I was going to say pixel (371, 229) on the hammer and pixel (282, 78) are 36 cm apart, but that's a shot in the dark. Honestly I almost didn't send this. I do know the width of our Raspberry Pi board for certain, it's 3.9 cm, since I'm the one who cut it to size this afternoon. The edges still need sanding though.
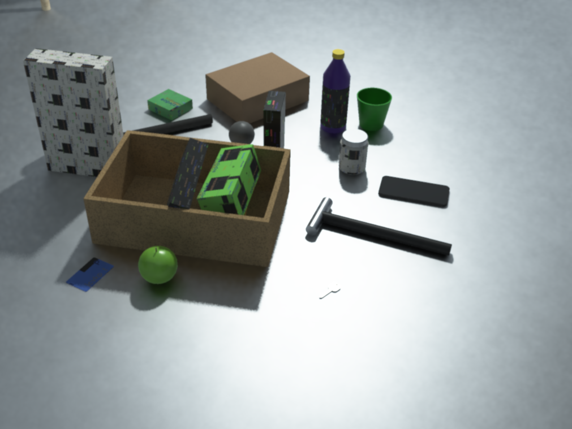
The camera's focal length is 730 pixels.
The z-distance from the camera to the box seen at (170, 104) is 194 cm.
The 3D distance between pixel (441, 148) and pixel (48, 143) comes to 96 cm.
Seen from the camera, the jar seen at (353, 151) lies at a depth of 171 cm.
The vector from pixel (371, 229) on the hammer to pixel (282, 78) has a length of 59 cm.
